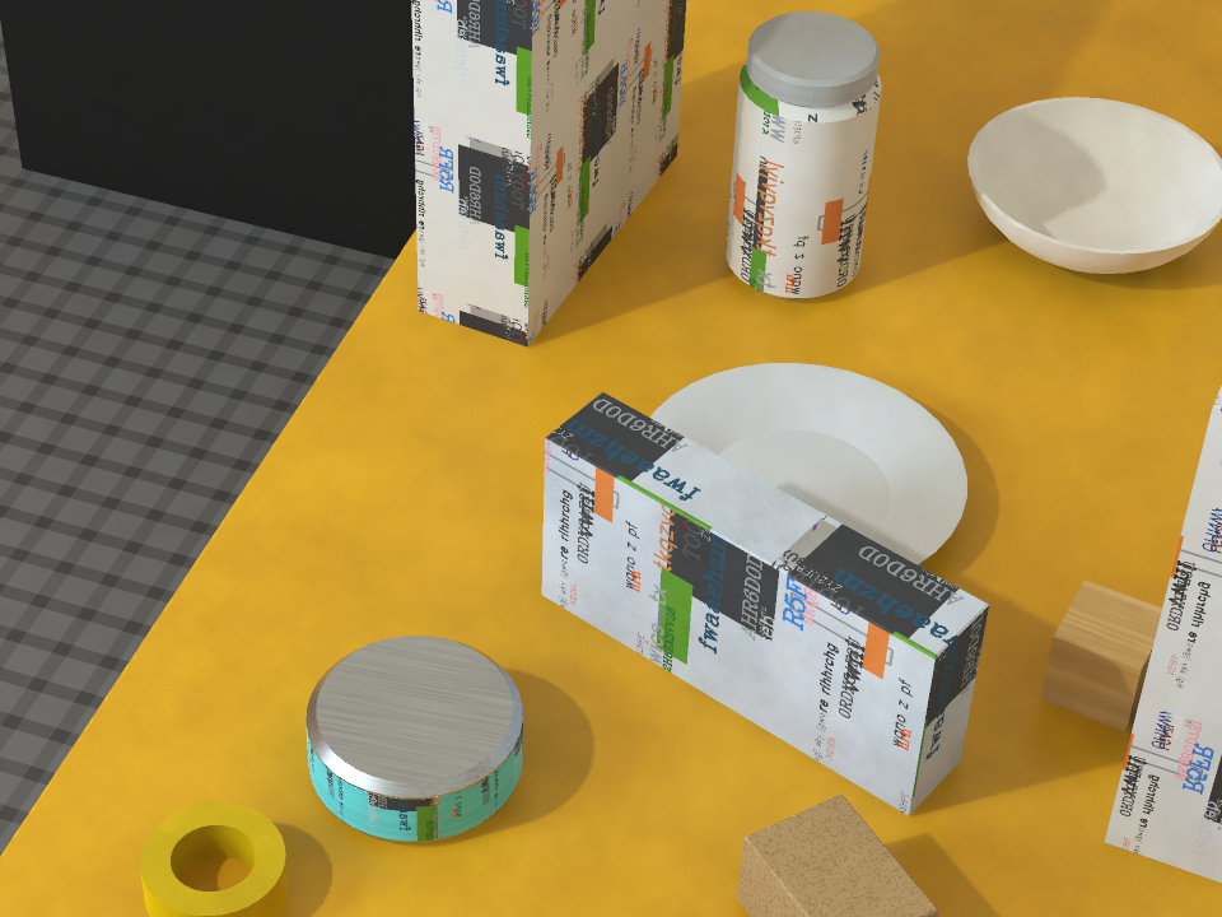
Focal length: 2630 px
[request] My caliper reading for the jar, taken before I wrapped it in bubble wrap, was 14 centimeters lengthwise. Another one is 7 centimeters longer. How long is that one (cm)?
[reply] 21 centimeters
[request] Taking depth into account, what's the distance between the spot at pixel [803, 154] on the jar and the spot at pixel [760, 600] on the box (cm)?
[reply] about 27.4 centimeters
